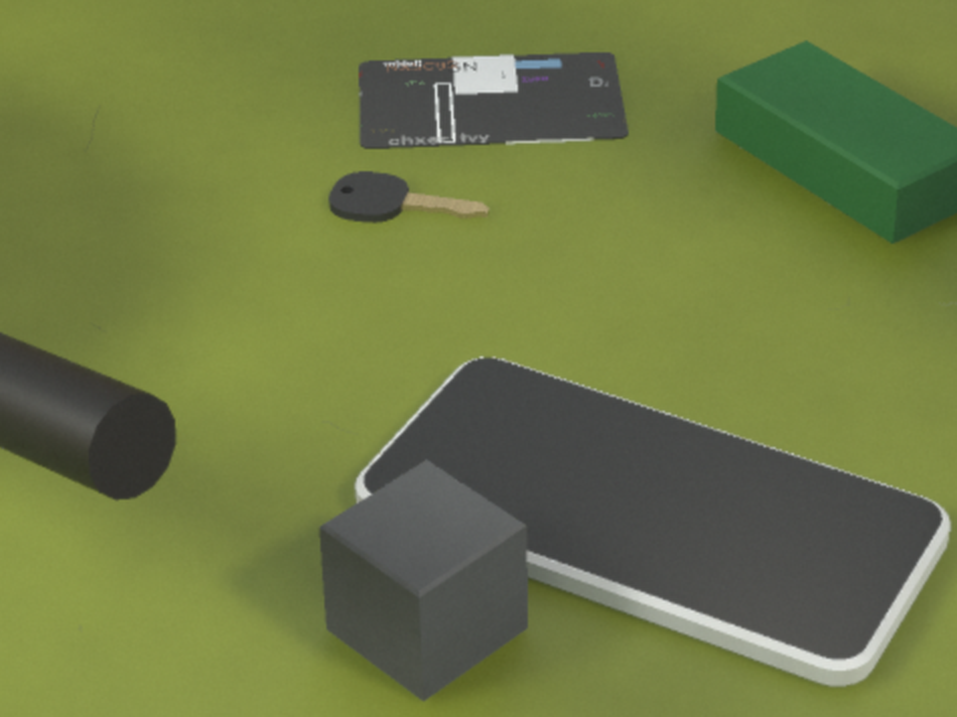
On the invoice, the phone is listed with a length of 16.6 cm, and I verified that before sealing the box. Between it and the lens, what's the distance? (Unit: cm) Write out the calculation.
Physical size ≈ 16.6 cm, as given
Endpoints: (400, 433), (912, 603)
Apparent size = √((912 - 400)² + (603 - 433)²) = 539 px
Focal length ≈ 2500 px
Distance = focal length × physical size / apparent size = 2500 × 16.6 / 539 = 77.0 cm
